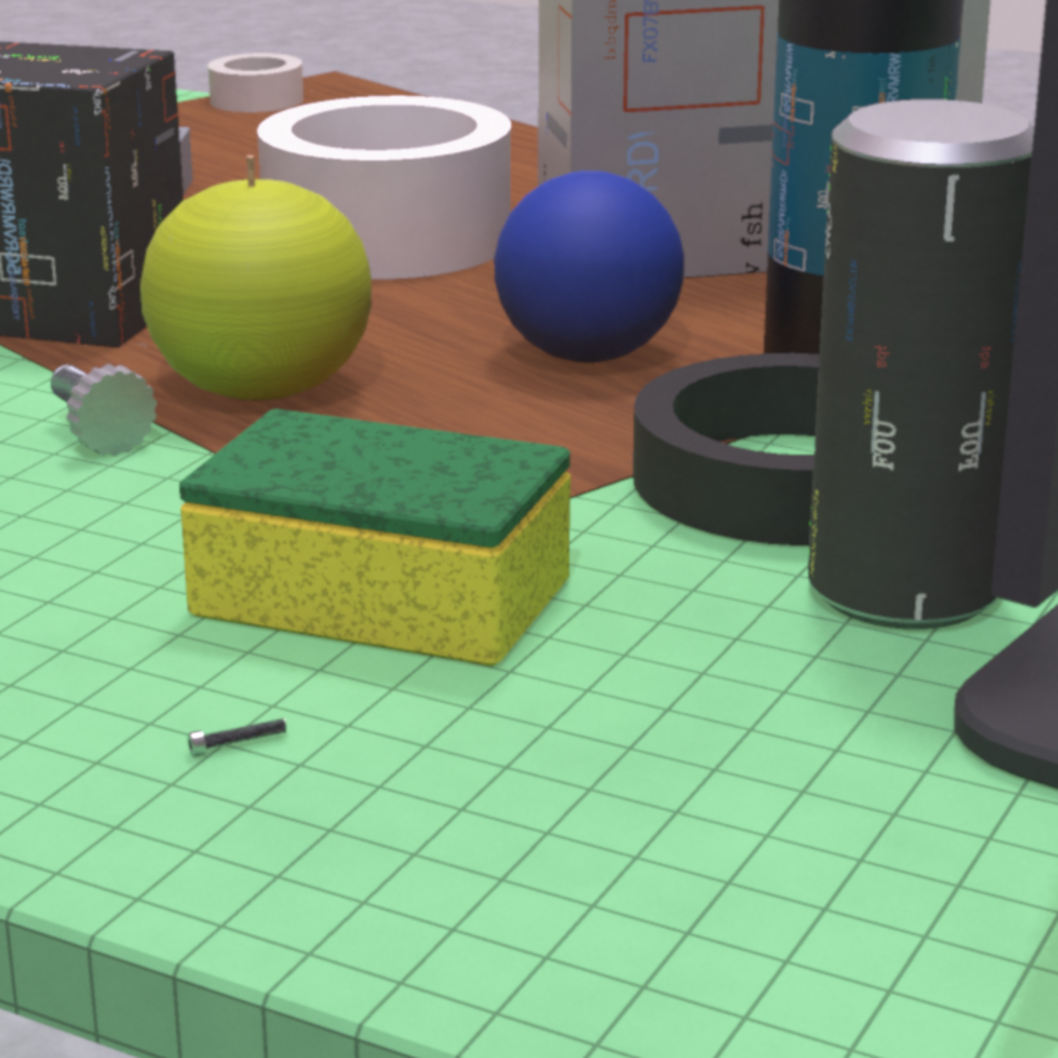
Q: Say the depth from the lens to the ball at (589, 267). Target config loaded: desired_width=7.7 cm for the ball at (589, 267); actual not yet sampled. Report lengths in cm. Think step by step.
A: Physical span: about 6.4 cm
Edges: (494, 266), (682, 266)
Apparent span = 682 - 494 = 188 px
Focal length: about 2340 px
Distance = focal length * physical span / apparent span = 2340 * 6.4 / 188 = 79.7 cm
